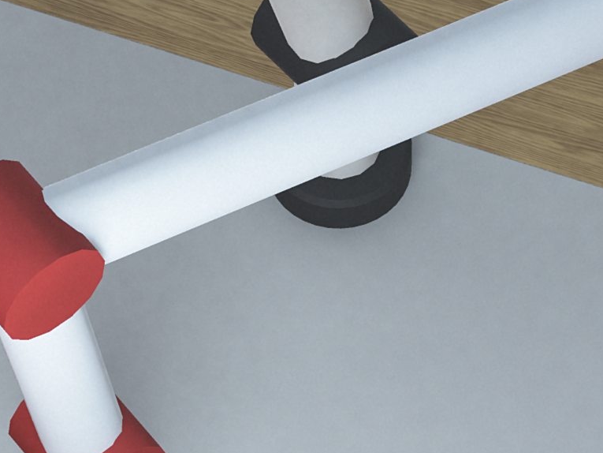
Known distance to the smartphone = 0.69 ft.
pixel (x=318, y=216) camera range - 7 ft
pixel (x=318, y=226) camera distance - 7 ft
